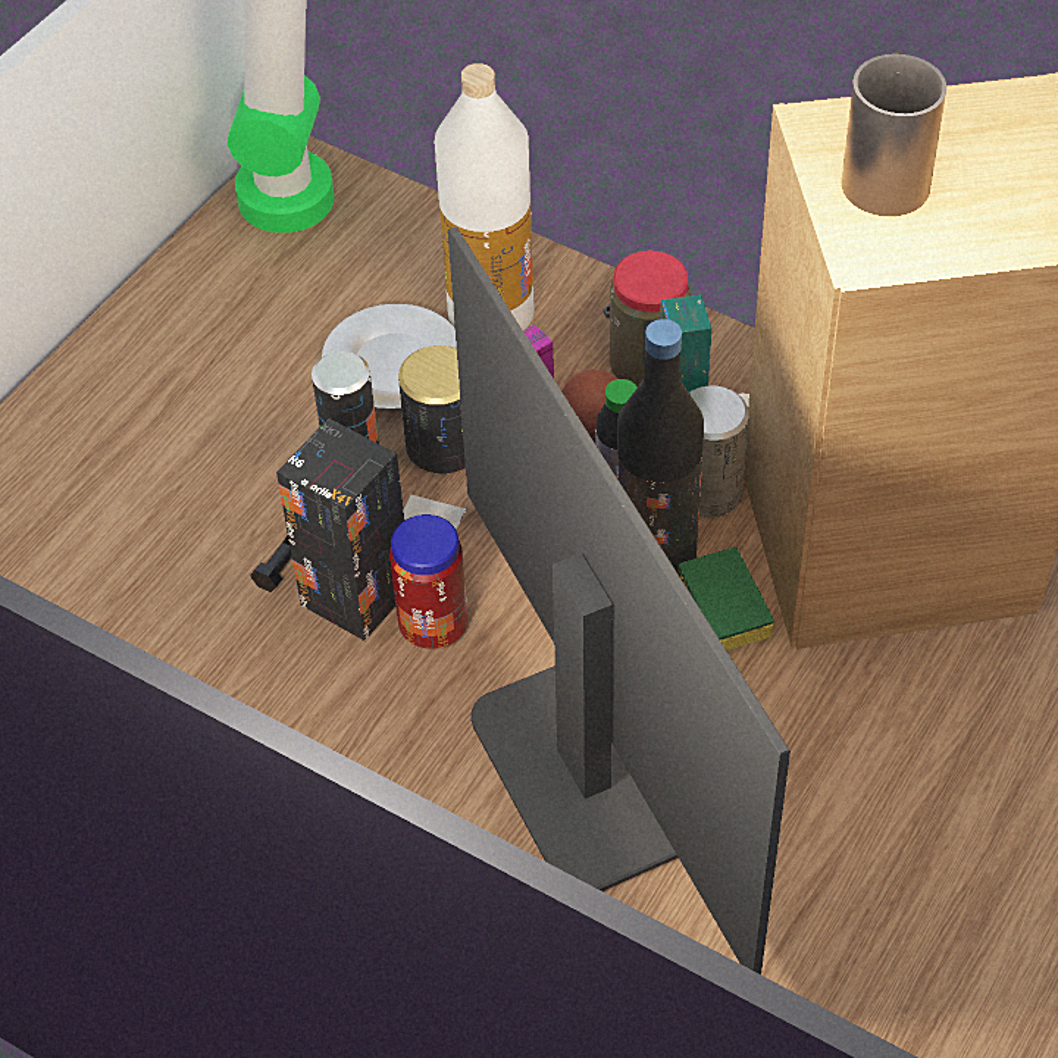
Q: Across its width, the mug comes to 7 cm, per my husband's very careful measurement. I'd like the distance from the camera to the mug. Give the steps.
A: Physical size = 7.0 cm (from the question)
Edge pixels: (849, 126), (937, 140)
Apparent size = sqrt((937 - 849)^2 + (140 - 126)^2) = 89 px
Focal length: about 2180 px
Distance from the camera = focal length * physical size / apparent size = 2180 * 7.0 / 89 = 171.5 cm
